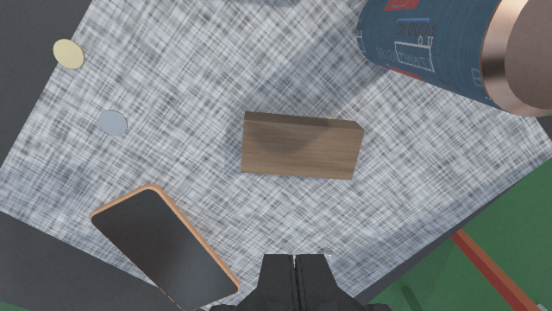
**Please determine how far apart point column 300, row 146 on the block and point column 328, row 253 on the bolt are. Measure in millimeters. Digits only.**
134

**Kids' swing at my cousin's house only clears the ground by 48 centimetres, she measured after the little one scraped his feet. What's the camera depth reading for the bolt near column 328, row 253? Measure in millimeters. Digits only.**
284

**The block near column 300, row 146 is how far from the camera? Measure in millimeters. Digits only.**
215

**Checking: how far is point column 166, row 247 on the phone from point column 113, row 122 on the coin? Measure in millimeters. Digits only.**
130

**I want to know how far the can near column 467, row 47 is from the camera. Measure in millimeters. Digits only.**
91

